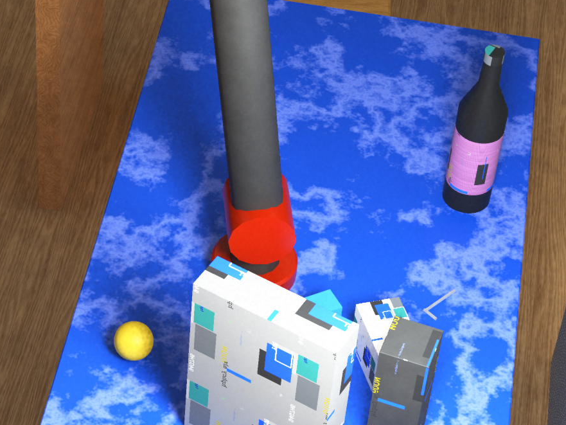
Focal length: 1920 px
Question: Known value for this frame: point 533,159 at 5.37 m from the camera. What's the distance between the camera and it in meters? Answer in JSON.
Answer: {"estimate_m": 5.37}

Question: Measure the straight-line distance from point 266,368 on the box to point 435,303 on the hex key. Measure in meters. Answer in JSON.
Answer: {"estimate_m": 0.56}

